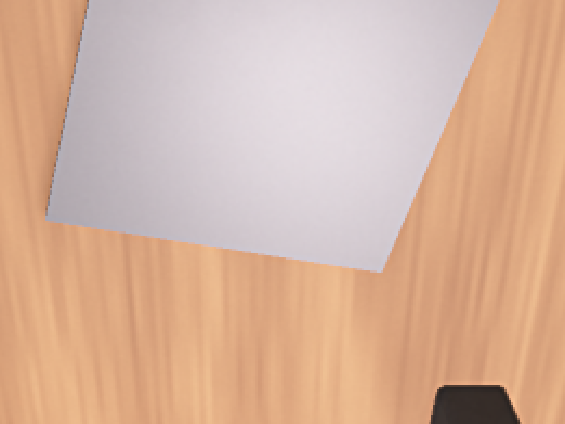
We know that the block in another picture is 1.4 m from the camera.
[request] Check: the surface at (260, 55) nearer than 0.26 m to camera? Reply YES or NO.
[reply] YES
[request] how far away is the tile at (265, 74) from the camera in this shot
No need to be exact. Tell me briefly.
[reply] The range from the camera to the tile at (265, 74) is 0.21 m.
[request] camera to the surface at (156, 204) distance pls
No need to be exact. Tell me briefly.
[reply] Measured from the camera, the surface at (156, 204) is 0.23 m away.
